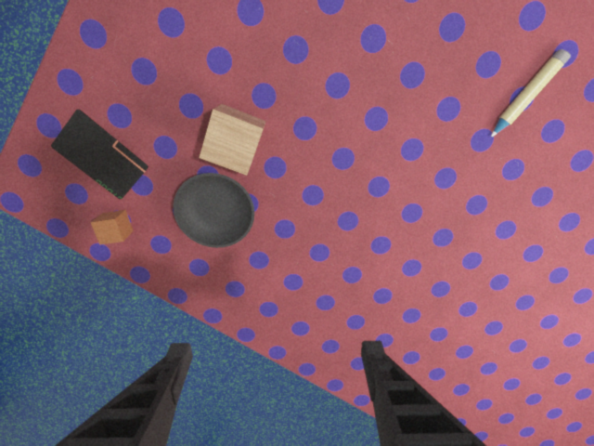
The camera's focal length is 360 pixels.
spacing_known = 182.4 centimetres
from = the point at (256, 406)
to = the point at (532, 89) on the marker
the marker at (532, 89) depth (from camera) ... 34.6 centimetres
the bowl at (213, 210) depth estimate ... 39.9 centimetres
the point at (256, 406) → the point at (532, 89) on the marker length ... 182.4 centimetres
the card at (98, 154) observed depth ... 37.5 centimetres
